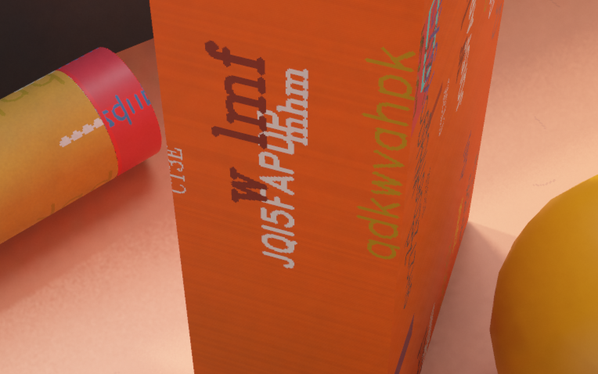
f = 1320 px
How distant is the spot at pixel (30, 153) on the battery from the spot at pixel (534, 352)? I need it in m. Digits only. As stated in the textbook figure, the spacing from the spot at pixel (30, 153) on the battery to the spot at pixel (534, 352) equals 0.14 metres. 0.14
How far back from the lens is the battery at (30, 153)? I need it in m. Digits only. 0.34
